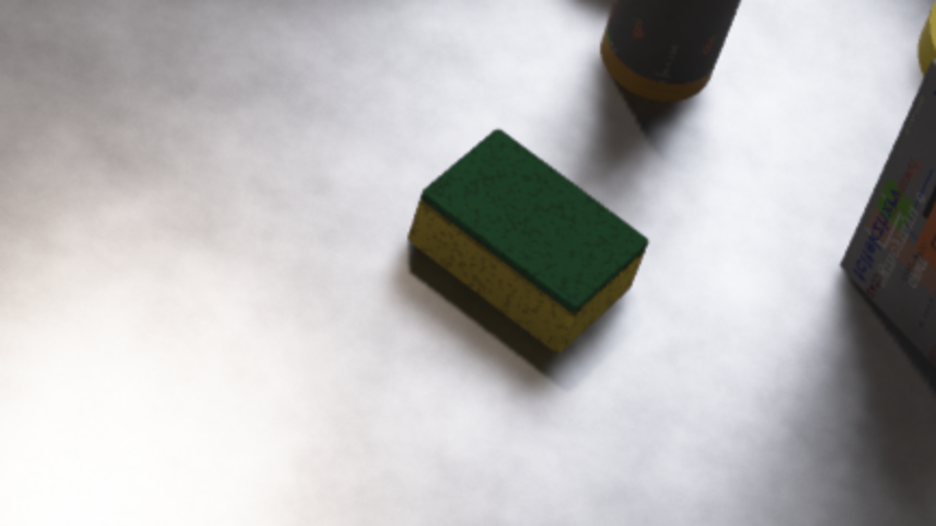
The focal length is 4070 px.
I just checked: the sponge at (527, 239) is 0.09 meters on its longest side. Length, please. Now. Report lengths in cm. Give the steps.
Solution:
Physical size = 9.0 cm (as stated)
No estimate is needed, so the answer is 9.0 cm.
